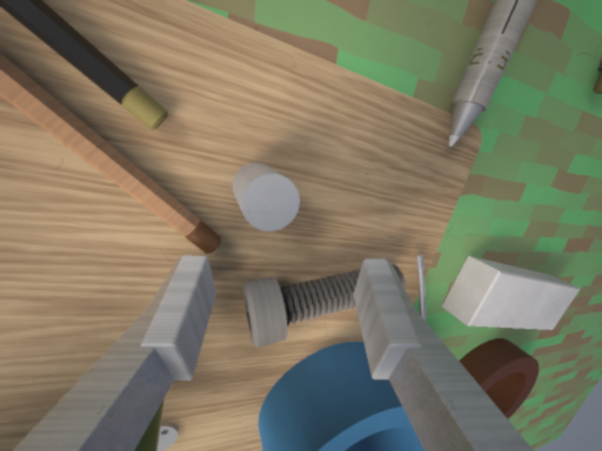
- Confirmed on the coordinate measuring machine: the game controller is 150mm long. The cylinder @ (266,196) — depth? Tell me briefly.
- The cylinder @ (266,196) has a depth from the camera of 92mm.
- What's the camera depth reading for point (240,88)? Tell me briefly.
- The camera sees point (240,88) at a depth of 103mm.
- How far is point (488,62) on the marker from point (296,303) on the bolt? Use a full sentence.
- The vector from point (488,62) on the marker to point (296,303) on the bolt has a length of 147mm.
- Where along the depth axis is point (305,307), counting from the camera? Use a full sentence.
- Seen from the camera, point (305,307) lies at a depth of 124mm.
